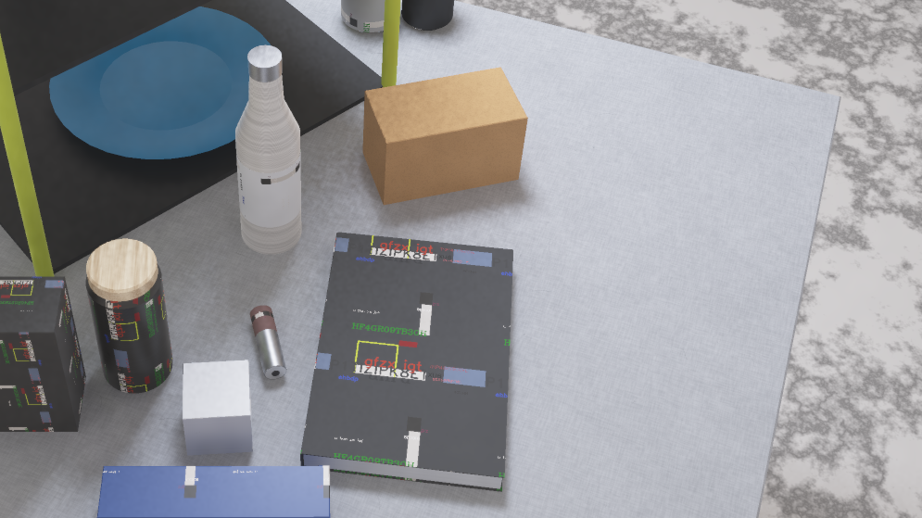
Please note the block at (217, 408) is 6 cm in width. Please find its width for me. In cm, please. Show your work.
True span ≈ 6.0 cm, as given
No estimate is needed, so the answer is 6.0 cm.
